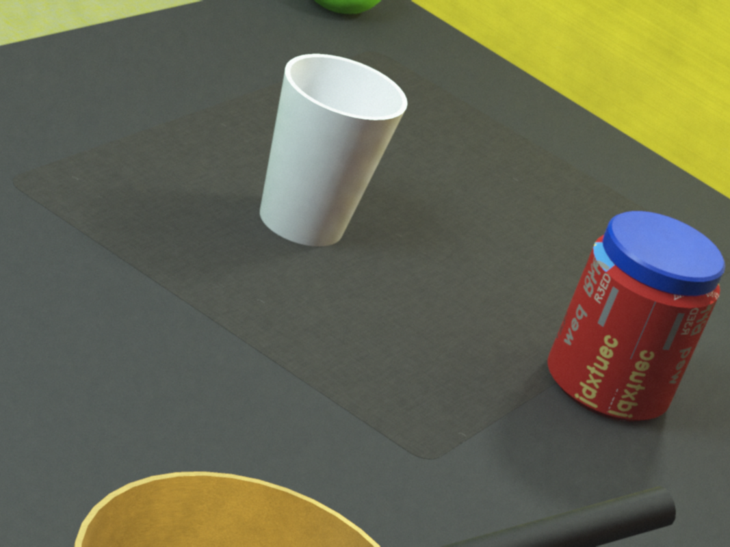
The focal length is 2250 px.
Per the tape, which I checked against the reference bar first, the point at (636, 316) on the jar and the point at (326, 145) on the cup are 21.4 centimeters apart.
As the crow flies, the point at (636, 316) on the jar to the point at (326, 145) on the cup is 21.4 centimeters.
